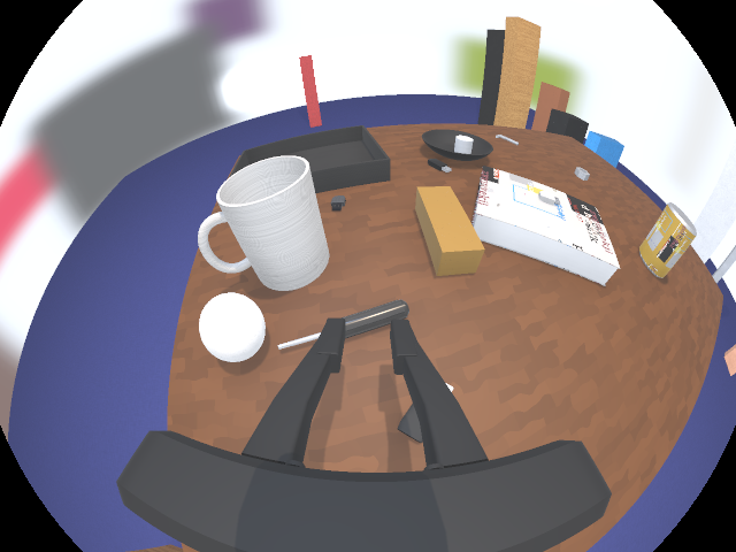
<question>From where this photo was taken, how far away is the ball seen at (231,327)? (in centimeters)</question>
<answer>15.4 cm</answer>
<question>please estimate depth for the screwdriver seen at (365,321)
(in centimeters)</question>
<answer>19 cm</answer>
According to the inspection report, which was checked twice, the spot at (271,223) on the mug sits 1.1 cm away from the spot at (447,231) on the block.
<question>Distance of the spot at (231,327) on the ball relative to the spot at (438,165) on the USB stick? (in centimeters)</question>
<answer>37 cm</answer>
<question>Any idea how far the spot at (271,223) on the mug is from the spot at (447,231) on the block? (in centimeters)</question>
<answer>I think there's been a mix-up: it looks like 15.7 cm, not 1.1 cm.</answer>
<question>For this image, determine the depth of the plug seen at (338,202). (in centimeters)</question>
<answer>31.1 cm</answer>
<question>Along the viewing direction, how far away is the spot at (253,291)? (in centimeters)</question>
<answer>23.5 cm</answer>
